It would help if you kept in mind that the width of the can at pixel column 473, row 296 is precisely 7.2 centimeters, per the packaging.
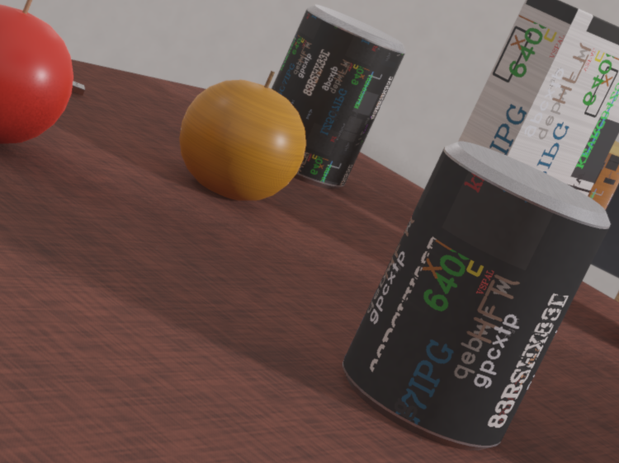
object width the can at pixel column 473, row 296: 7.2 centimeters
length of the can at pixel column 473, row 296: 11.9 centimeters
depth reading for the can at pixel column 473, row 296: 53.7 centimeters
